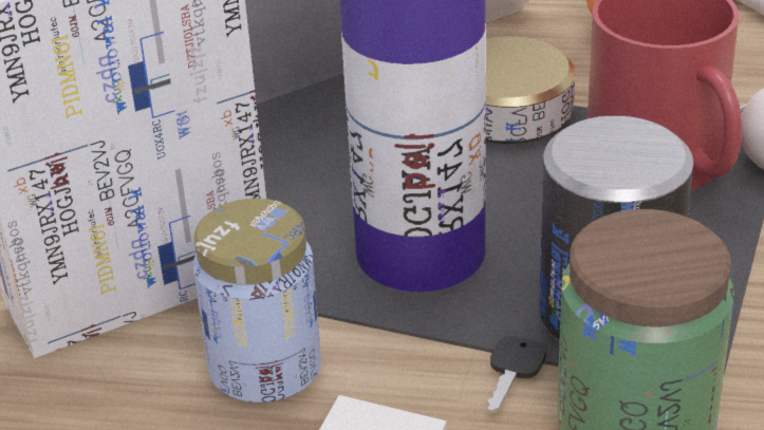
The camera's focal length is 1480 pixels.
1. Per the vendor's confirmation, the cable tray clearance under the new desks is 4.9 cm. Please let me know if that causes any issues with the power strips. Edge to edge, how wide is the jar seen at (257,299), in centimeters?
About 5.9 cm across.
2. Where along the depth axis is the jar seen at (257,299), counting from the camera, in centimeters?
I'd say 72.9 cm.
